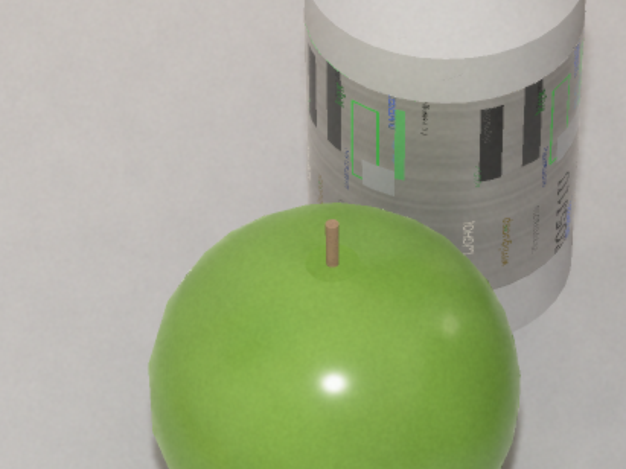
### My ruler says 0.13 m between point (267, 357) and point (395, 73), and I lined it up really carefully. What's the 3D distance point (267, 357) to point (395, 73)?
0.13 m

